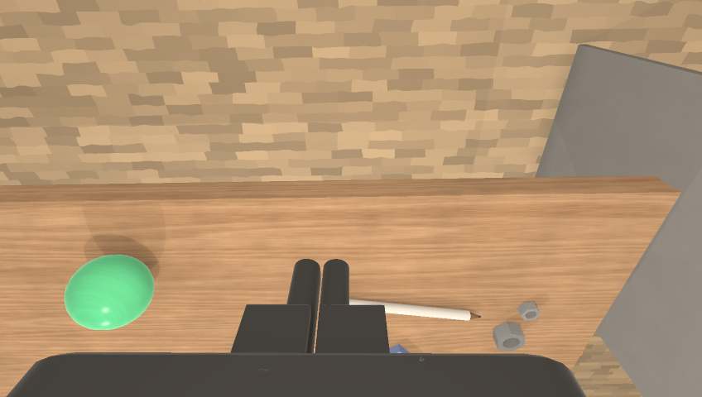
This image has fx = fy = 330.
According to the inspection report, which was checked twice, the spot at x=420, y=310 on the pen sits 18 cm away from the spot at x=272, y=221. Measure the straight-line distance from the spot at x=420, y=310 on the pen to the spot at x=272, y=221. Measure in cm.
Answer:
18 centimeters.
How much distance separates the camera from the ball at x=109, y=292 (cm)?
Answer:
Around 26.4 centimeters.
